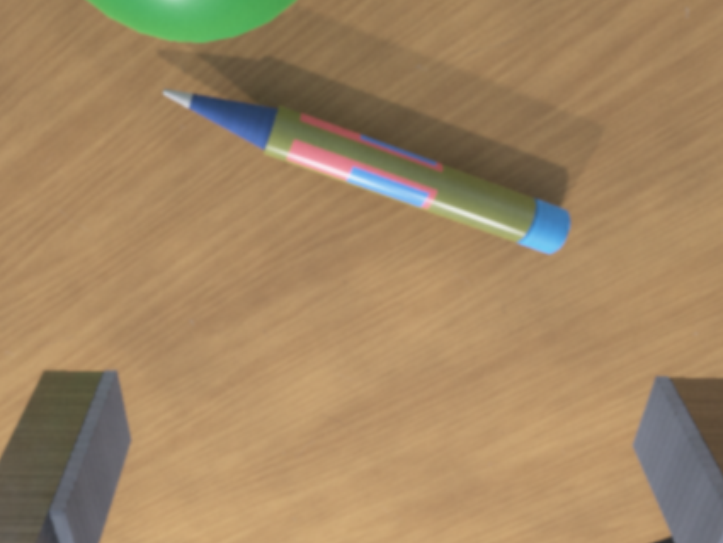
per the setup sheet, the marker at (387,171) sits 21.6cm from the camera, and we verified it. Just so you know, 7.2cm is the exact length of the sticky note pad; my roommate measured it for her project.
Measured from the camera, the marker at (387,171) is 21.6cm away.
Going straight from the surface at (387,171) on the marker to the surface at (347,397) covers 10.6cm.
